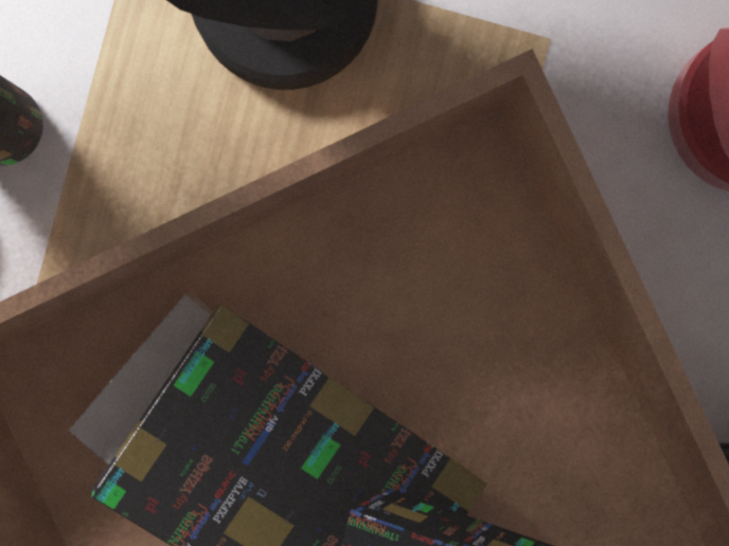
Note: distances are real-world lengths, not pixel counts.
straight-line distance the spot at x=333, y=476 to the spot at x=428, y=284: 0.15 metres
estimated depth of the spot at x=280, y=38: 0.79 metres
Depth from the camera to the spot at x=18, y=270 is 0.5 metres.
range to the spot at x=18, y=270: 0.5 metres
